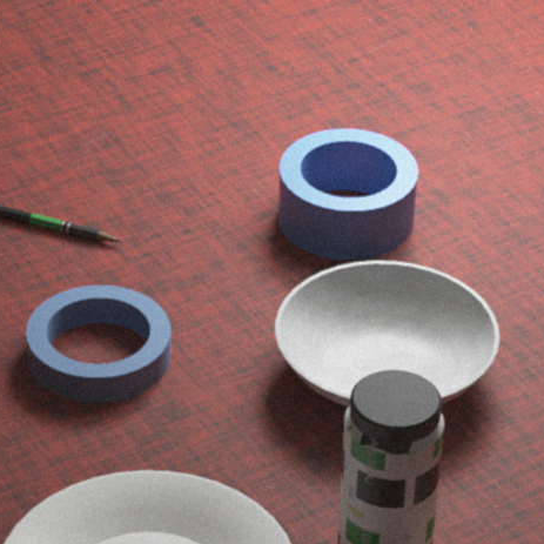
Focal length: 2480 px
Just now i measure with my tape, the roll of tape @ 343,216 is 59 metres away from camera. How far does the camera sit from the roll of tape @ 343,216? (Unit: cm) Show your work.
59 metres can't be right, so I'll go by the picture.
Real size ≈ 10.5 cm
Opposite edges: (279, 191), (415, 197)
Size in pixels = √((415 - 279)² + (197 - 191)²) = 136 px
Depth = focal length · real size / size in pixels = 2480 · 10.5 / 136 = 191.5 cm
